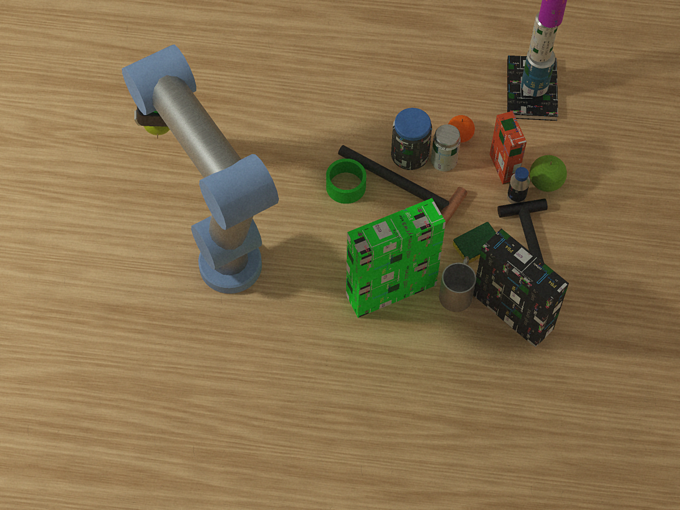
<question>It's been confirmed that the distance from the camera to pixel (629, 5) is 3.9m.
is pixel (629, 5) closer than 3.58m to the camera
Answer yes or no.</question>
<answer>no</answer>
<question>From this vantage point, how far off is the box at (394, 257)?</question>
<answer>The camera is 3.23m from the box at (394, 257).</answer>
